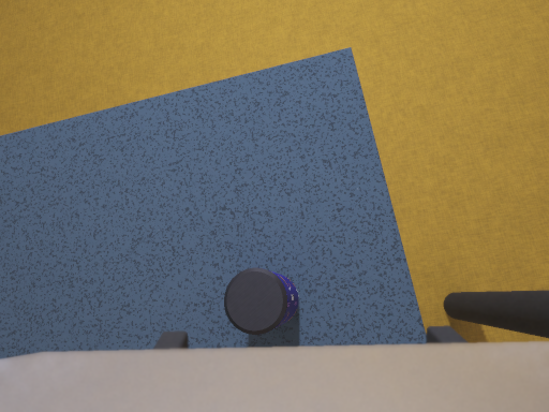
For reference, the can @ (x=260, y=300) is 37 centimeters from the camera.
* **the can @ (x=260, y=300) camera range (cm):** 37
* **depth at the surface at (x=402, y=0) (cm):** 155
